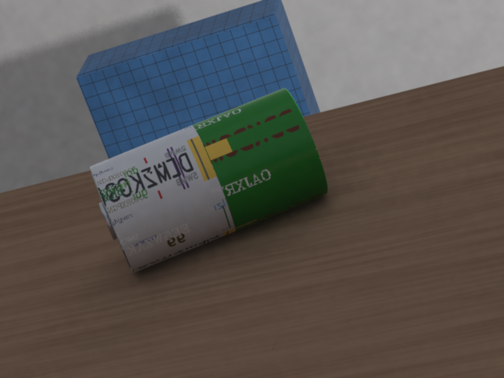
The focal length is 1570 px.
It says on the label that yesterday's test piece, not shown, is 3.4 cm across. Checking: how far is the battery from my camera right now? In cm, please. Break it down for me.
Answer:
Real size: about 3.2 cm
Endpoints: (187, 127), (230, 232)
Size in the image = sqrt((230 - 187)^2 + (232 - 127)^2) = 113 px
Depth = focal length * real size / size in the image = 1570 * 3.2 / 113 = 44.5 cm
